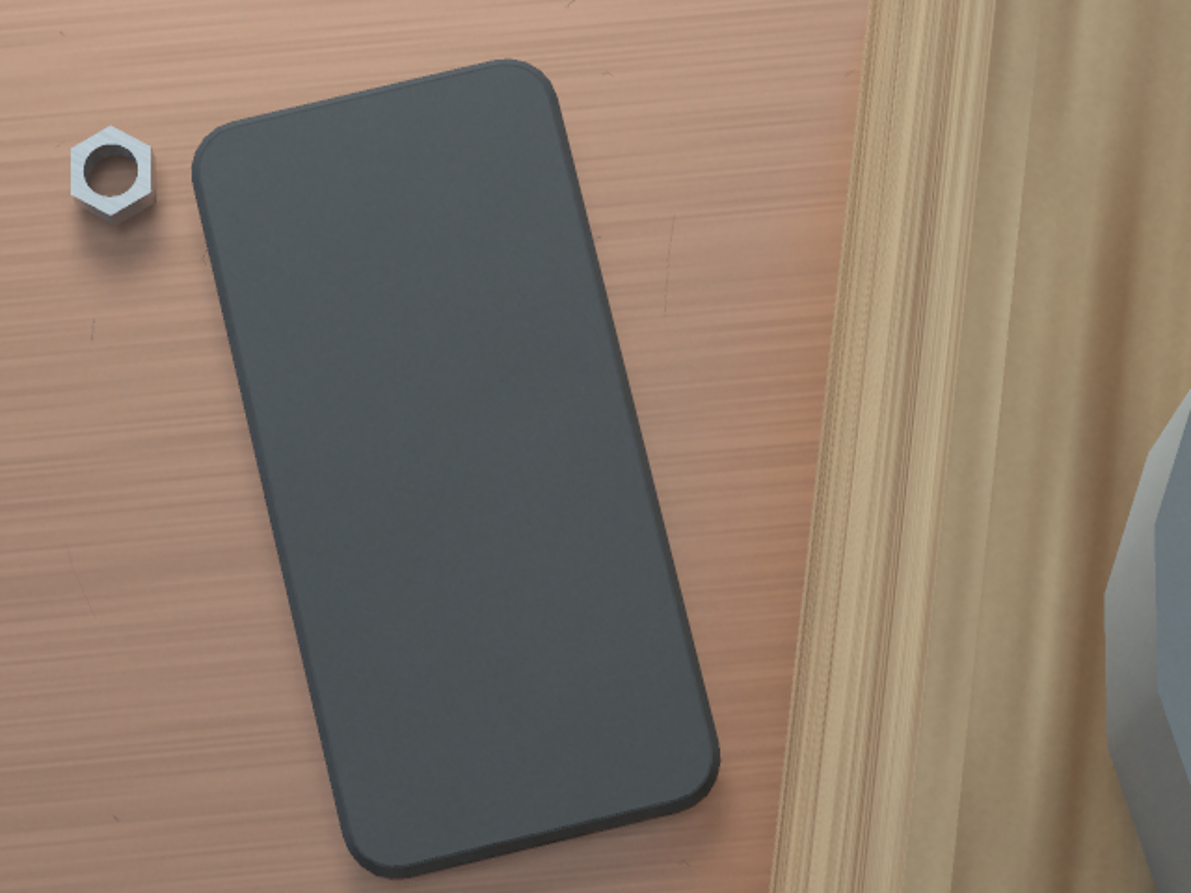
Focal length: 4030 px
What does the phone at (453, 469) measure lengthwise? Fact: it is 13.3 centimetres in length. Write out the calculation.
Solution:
Actual size = 13.3 cm (your figure)
No estimate is needed, so the answer is 13.3 cm.
